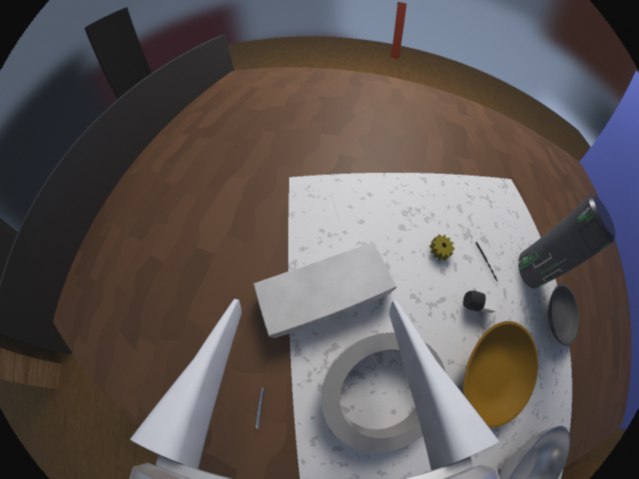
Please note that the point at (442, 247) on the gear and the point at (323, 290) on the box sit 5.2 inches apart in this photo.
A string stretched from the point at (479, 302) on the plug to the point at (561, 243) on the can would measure 4.5 inches.
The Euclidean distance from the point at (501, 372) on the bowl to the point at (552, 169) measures 19.3 inches.
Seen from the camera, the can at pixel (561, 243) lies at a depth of 5.2 inches.
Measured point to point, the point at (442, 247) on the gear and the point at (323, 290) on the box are 5.2 inches apart.
